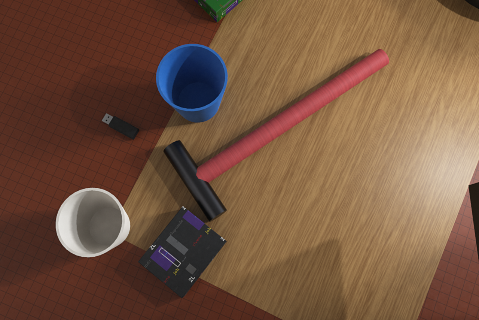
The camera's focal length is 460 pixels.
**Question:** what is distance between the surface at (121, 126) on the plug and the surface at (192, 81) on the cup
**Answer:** Around 0.114 m.

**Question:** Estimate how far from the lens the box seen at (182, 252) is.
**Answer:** Around 0.566 m.

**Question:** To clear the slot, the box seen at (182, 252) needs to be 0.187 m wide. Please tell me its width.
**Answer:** Around 0.07 m.

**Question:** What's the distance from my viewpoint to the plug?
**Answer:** Around 0.617 m.

